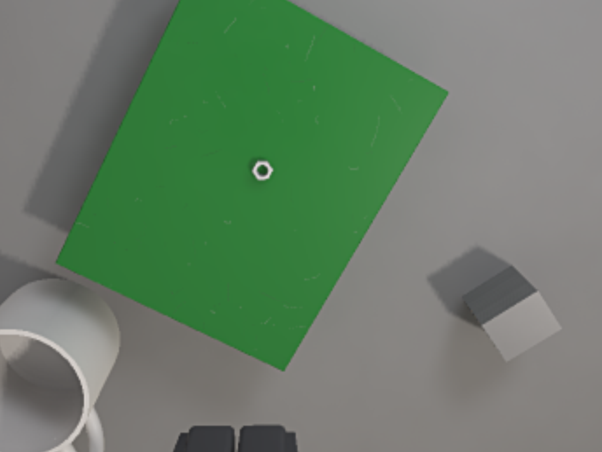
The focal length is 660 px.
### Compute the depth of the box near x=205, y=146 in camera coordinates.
14.3 in.

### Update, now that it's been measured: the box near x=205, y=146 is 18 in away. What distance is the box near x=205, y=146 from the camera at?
18 in.

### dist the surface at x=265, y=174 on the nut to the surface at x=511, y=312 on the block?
8.7 in.

